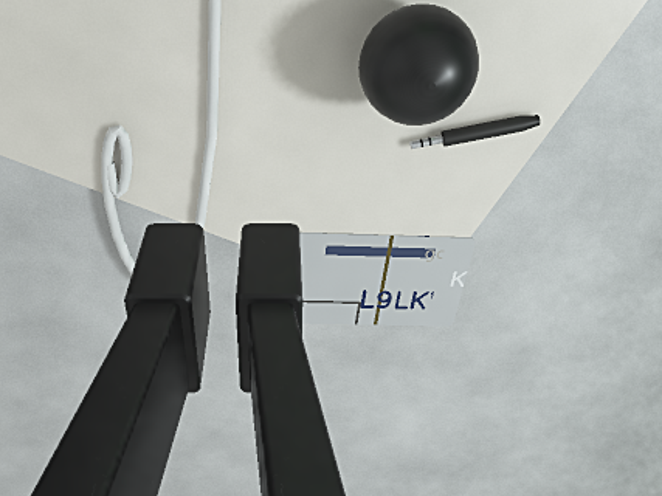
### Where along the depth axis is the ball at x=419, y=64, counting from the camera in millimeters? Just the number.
216

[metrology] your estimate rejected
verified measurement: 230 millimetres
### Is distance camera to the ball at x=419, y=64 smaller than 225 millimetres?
No.

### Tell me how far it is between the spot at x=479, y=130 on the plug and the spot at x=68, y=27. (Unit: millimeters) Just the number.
179

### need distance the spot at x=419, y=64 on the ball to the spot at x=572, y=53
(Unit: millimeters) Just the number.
89

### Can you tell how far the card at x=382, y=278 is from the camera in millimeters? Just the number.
336

